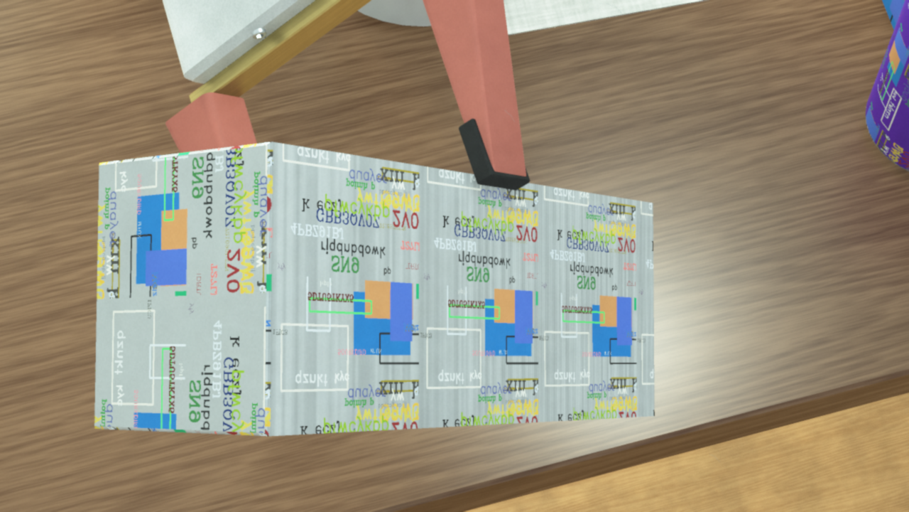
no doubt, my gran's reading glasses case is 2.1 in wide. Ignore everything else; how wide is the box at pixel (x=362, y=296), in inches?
Approx. 3 in.
